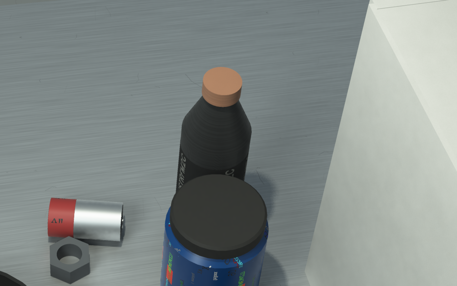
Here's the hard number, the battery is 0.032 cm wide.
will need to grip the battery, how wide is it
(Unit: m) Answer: I think there's been a mix-up: it looks like 0.032 m, not 0.032 cm.
